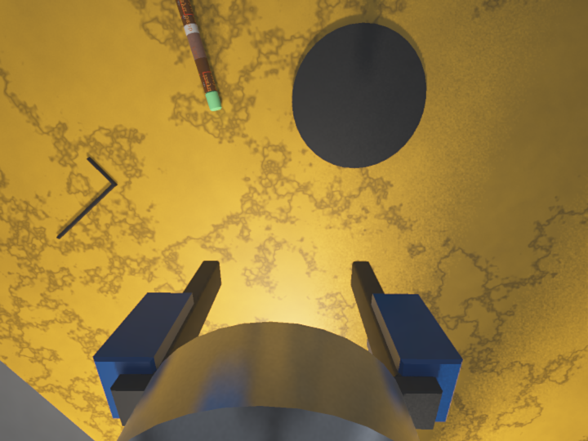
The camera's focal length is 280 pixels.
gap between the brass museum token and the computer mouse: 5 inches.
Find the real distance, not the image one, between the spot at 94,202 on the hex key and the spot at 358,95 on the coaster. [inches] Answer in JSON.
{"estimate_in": 9}

